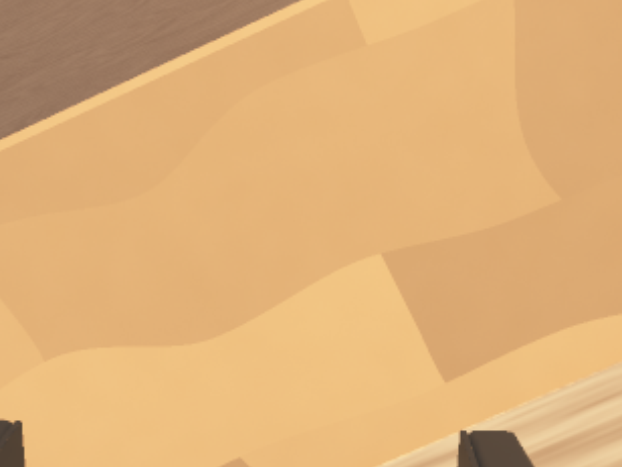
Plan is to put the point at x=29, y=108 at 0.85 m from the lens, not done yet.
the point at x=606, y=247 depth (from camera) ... 0.158 m
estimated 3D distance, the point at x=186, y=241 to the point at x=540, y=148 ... 0.073 m
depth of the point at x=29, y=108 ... 1.113 m
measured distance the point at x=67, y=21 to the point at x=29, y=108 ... 0.133 m
